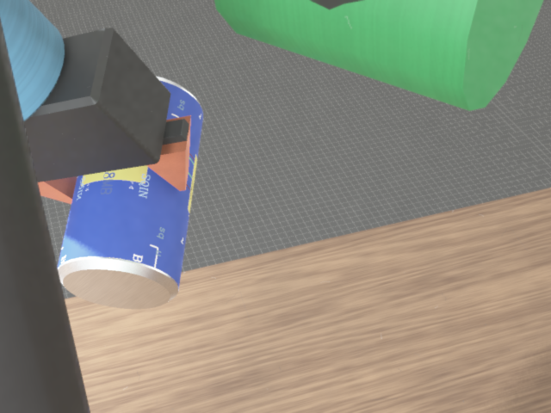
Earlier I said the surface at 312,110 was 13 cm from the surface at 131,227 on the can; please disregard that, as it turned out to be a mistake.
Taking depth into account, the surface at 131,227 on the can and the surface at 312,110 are 159.8 cm apart.
